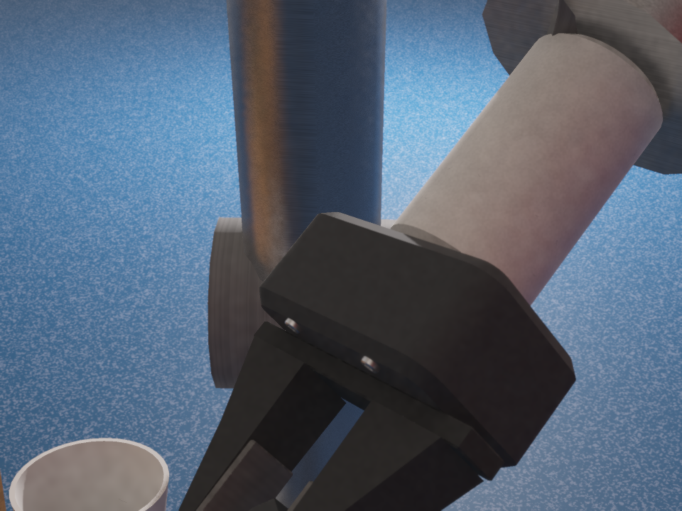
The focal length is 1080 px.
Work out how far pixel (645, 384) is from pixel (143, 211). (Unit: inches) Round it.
Approx. 25 in
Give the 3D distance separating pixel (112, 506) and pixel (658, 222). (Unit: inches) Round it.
Approx. 31 in
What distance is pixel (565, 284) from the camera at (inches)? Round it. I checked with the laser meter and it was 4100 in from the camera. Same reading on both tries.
Roughly 43 in. The 4100 in figure must have the wrong number or unit.
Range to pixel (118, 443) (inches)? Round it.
Approx. 26 in
